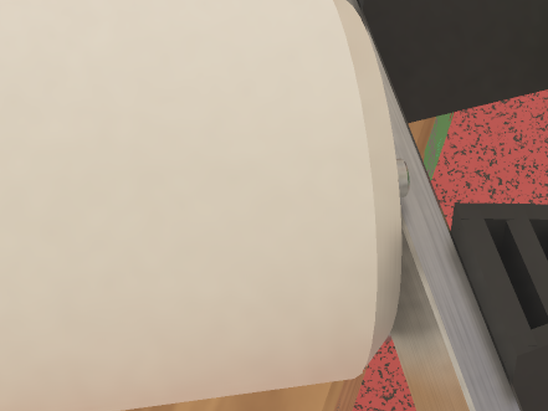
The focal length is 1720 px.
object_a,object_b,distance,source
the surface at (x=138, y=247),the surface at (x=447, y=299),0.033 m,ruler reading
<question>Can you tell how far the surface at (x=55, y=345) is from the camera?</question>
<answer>0.184 m</answer>
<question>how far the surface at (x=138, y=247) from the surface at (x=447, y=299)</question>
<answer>0.033 m</answer>
